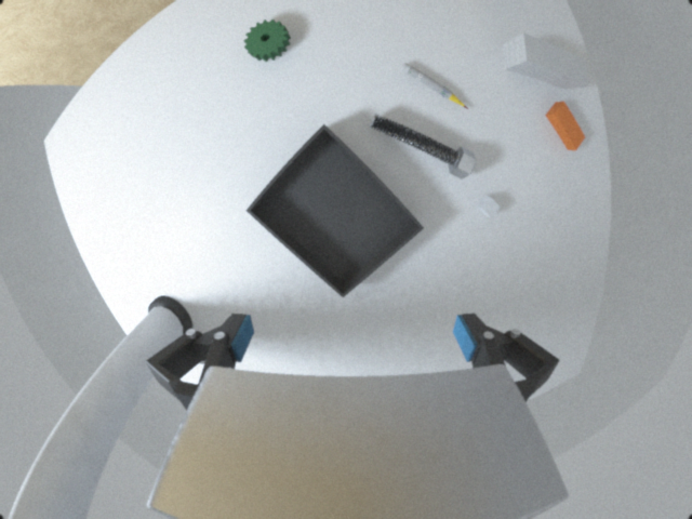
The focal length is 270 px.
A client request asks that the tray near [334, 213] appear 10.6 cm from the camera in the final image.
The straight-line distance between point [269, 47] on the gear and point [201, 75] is 10.1 cm.
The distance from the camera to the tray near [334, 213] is 31.6 cm.
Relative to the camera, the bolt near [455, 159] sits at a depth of 26.7 cm.
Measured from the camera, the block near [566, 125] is 23.8 cm away.
